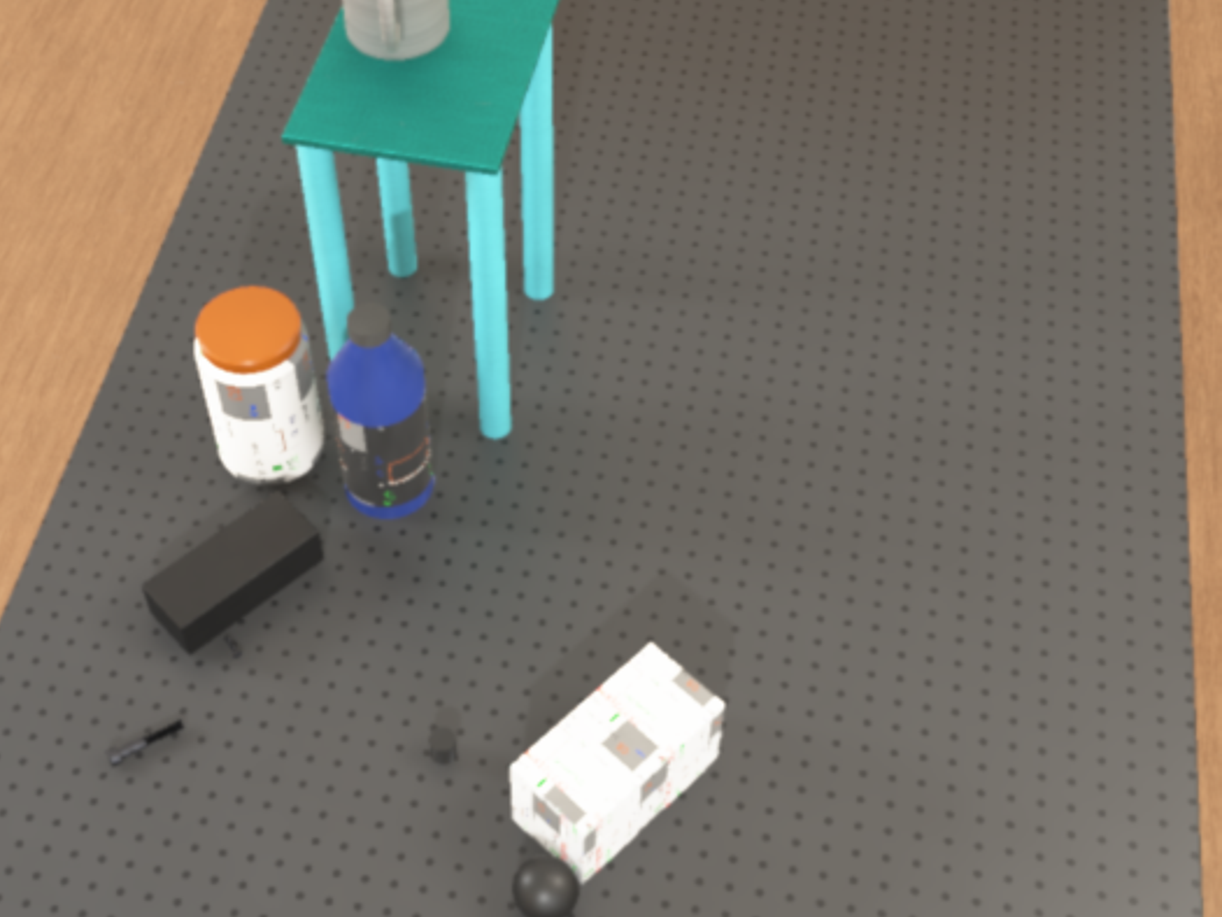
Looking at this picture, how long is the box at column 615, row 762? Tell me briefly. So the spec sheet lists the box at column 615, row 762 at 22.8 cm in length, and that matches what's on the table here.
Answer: 22.8 cm end to end.
